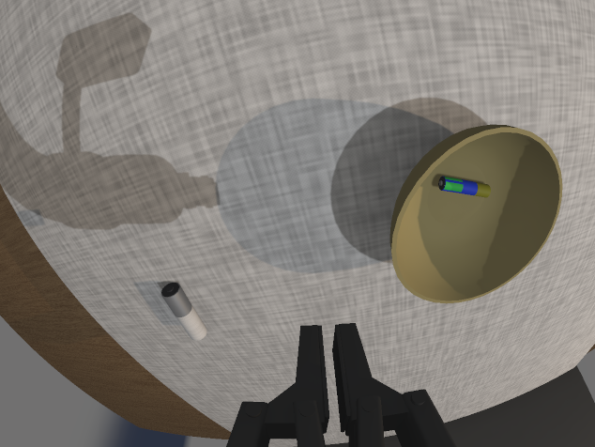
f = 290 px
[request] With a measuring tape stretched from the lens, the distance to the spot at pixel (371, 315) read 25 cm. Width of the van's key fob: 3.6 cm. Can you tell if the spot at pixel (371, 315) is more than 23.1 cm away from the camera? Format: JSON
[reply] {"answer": true}
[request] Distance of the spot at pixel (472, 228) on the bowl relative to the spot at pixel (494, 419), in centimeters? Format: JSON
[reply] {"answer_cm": 62.8}
